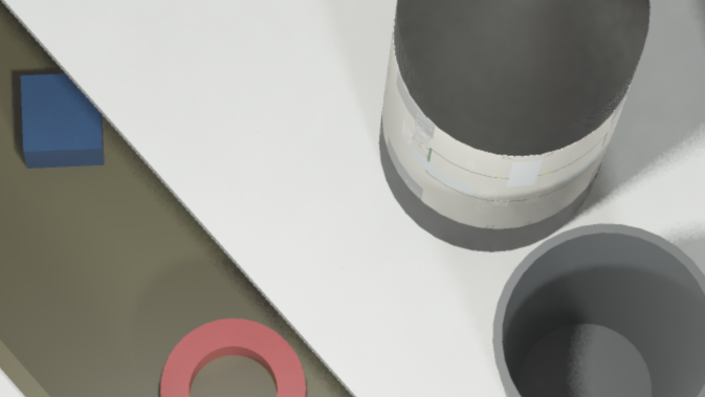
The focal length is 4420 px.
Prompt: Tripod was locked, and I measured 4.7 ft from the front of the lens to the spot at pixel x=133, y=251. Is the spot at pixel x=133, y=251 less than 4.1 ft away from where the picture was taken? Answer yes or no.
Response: No.

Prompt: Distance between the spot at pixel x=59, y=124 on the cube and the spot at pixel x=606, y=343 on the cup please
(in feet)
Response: 0.7 ft.

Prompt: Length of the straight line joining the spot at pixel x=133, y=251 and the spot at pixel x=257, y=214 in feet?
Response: 0.4 ft.

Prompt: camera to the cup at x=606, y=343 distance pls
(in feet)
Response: 4.3 ft.

